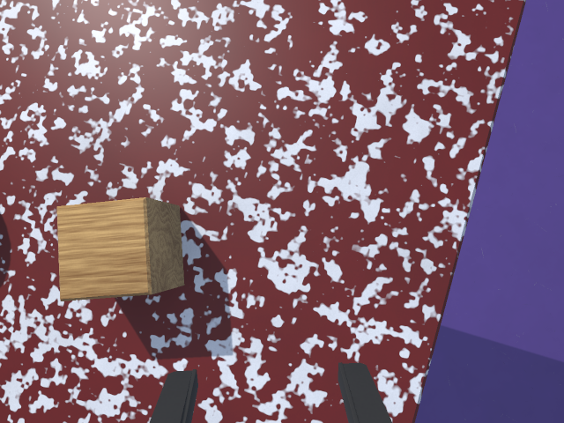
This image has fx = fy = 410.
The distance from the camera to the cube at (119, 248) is 201 mm.
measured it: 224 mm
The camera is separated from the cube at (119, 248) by 224 mm.
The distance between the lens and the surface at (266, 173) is 272 mm.
